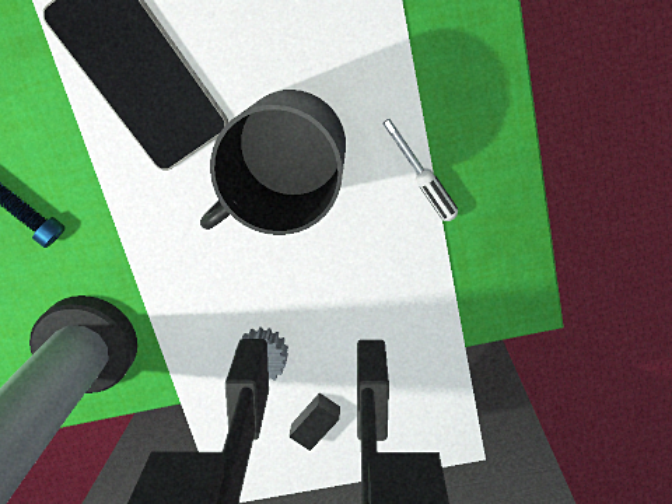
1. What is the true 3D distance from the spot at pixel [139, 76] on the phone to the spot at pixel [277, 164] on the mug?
126 mm
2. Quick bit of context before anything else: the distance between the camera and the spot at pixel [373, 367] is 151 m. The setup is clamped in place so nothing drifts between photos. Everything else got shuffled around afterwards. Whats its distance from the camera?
It looks closer to 151 mm, so I'd double-check that 151 m.
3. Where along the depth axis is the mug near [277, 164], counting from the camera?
517 mm
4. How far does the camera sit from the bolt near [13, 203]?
528 mm
